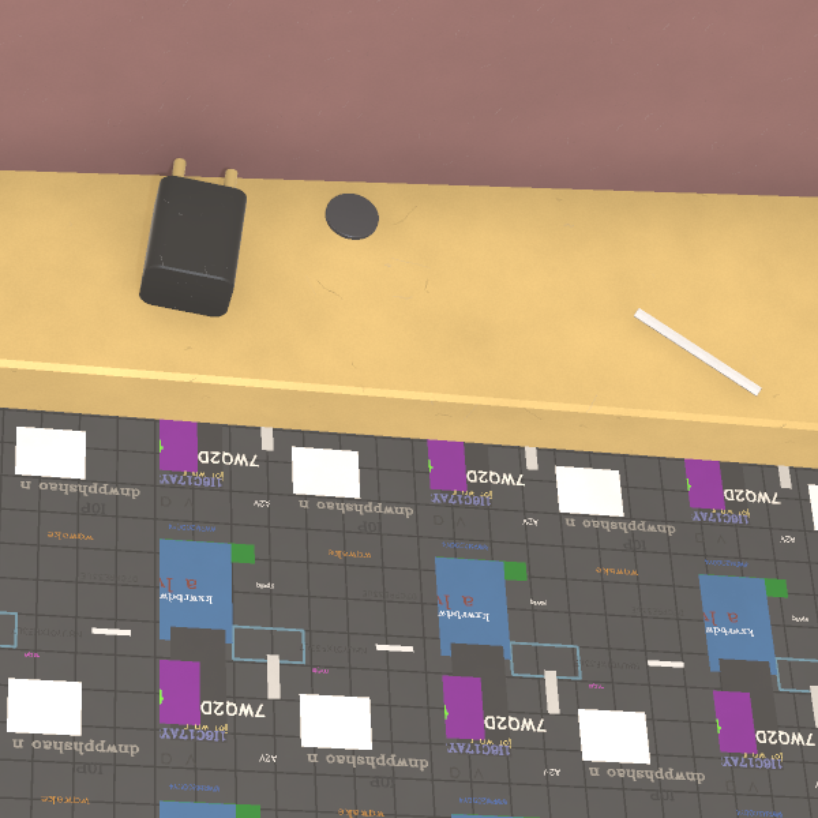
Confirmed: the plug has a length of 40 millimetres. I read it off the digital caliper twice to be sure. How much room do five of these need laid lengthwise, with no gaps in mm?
200 millimetres.
